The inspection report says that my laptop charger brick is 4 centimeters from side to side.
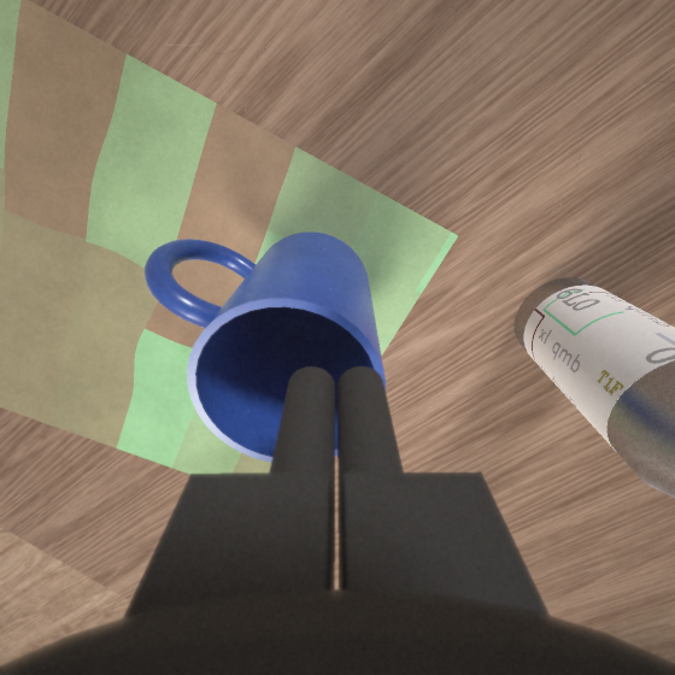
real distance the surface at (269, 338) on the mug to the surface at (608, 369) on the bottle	17 centimeters.
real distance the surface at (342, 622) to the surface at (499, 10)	23 centimeters.
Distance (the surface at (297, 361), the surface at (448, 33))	18 centimeters.
